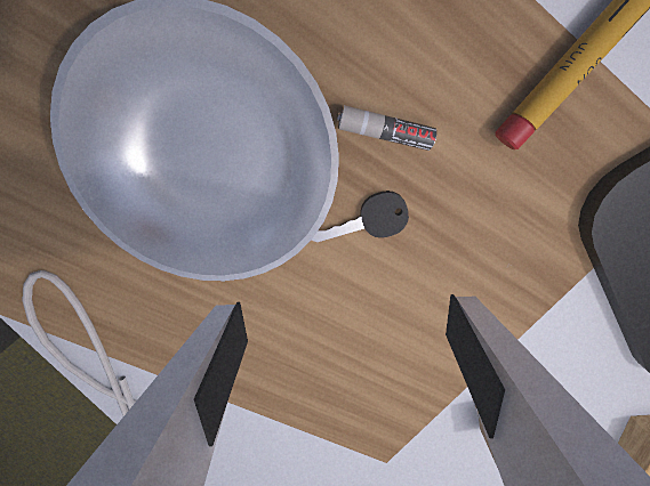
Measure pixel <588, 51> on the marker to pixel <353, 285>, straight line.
151 mm
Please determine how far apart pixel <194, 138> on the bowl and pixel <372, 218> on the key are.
93 mm
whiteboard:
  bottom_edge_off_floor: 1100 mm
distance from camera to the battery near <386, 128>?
148 mm
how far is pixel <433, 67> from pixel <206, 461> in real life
163 mm
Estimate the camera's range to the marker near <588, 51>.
133 mm
